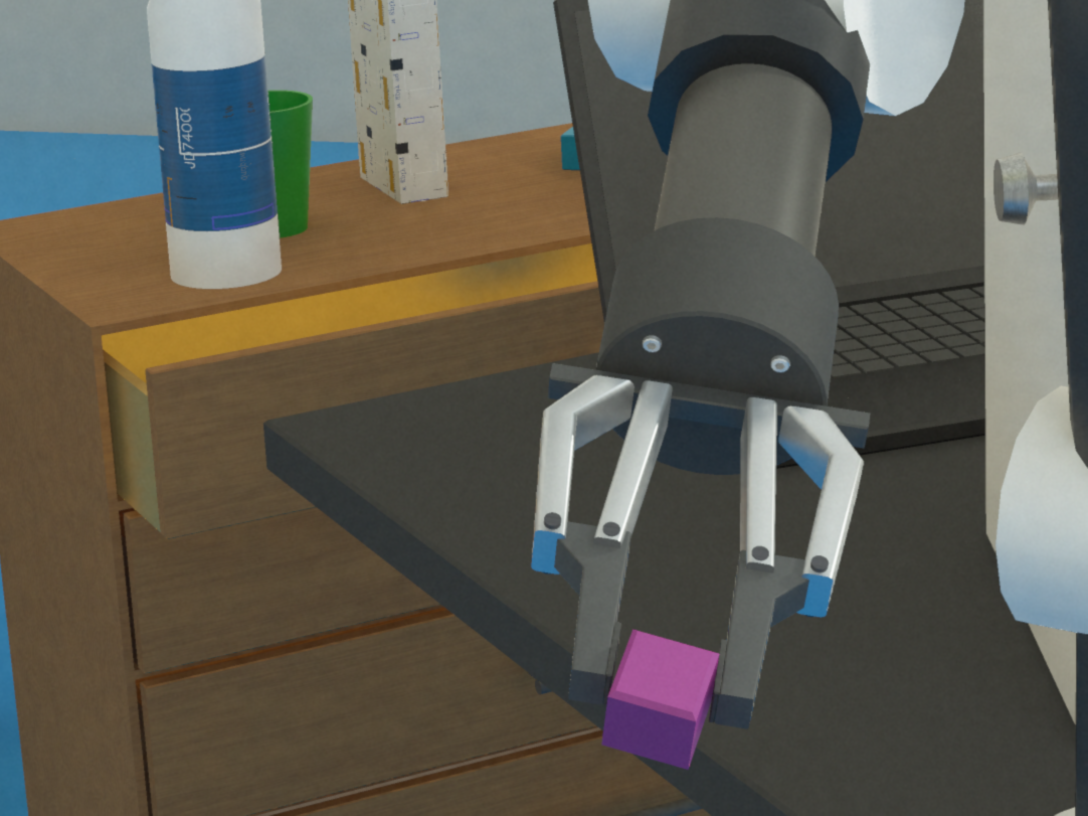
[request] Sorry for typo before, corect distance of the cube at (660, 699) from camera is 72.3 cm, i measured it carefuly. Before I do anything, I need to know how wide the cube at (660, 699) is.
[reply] 2.3 cm
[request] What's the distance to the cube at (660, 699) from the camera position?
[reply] 72.3 cm
